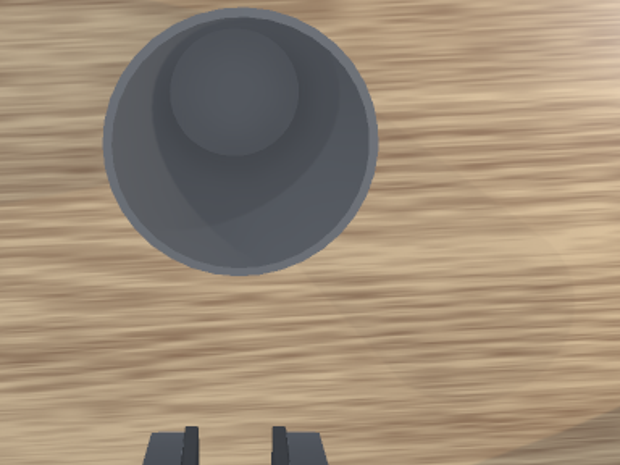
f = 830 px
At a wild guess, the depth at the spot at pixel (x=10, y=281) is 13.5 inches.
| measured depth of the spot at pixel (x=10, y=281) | 15.4 inches |
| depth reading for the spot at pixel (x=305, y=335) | 16.4 inches |
